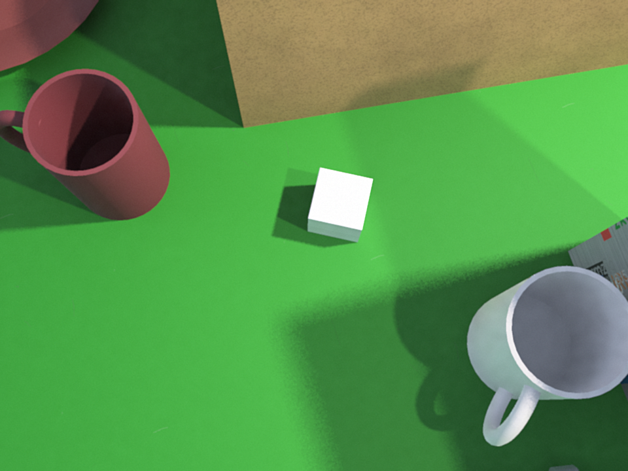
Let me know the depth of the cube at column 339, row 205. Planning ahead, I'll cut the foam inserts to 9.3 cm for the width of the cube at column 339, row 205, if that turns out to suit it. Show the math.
Physical size ≈ 3.6 cm
Edge pixels: (312, 199), (365, 210)
Apparent size = √((365 − 312)² + (210 − 199)²) = 54 px
Focal length ≈ 680 px
Distance = focal length × physical size / apparent size = 680 × 3.6 / 54 = 45.3 cm
